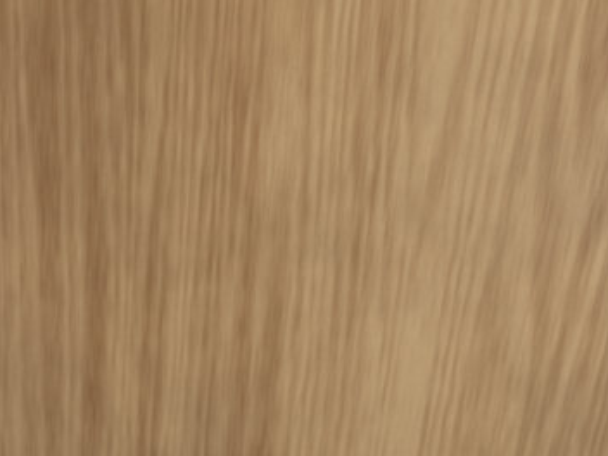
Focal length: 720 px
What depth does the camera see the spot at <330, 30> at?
25.1 cm.
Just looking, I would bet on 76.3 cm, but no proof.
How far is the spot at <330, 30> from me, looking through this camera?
Its depth is about 25.1 cm.
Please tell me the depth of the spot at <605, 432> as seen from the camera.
Depth: 22.7 cm.
